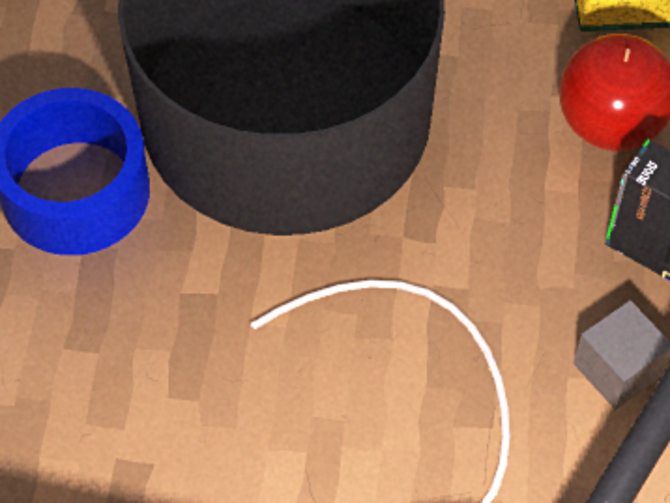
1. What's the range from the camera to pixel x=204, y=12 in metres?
1.221
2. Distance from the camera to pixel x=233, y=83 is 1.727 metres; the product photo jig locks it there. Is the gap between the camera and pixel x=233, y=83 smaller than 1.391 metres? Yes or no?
no
